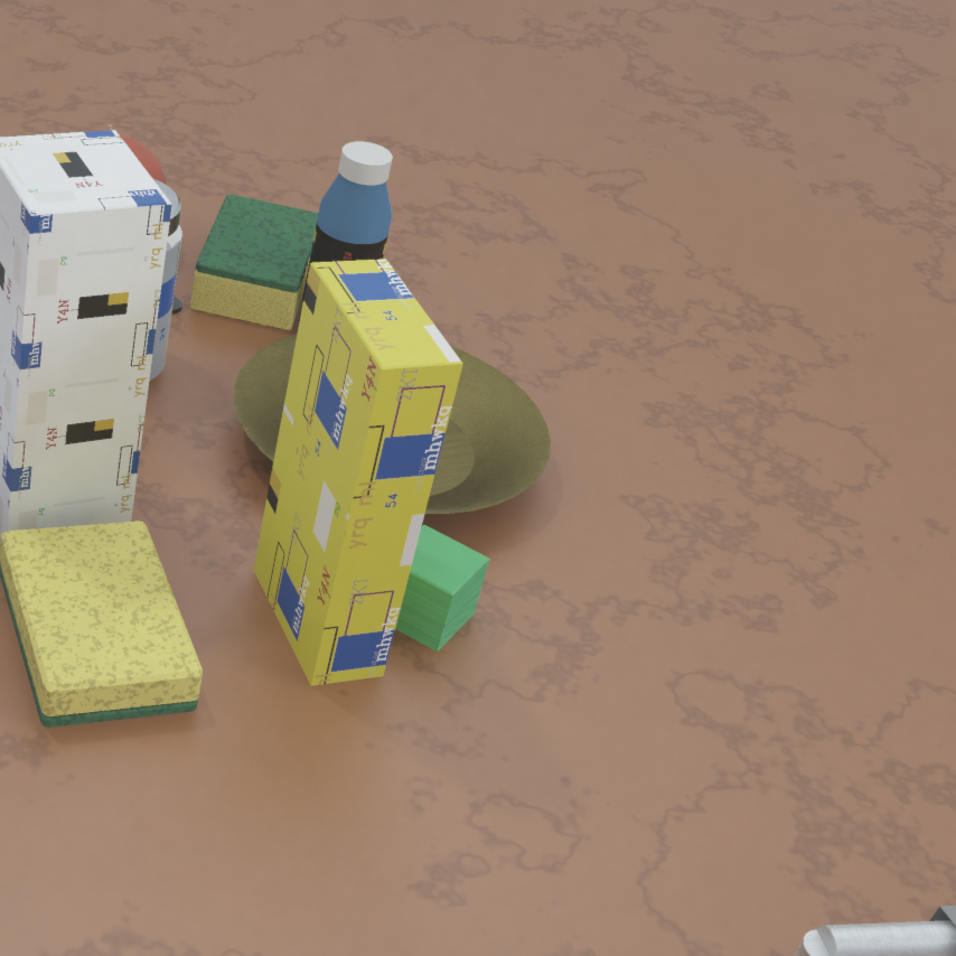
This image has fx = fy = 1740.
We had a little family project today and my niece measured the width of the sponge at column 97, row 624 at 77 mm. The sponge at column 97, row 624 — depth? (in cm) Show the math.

Physical size = 7.7 cm (given)
Opposite edges: (19, 643), (175, 600)
Size in the image = √((175 − 19)² + (643 − 600)²) = 162 px
Distance from the camera = focal length × physical size / size in the image = 1740 × 7.7 / 162 = 82.7 cm
